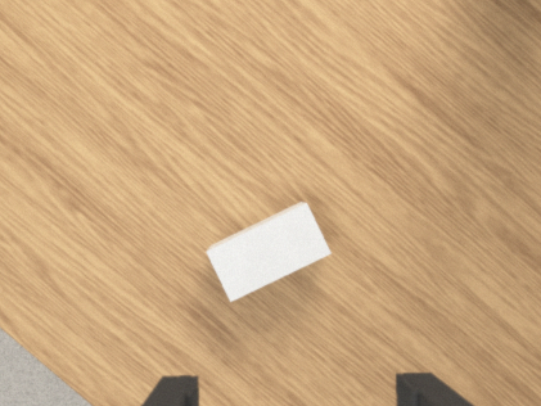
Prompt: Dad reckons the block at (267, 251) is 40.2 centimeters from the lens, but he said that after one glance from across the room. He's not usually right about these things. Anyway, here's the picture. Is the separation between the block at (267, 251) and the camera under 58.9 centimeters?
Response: yes

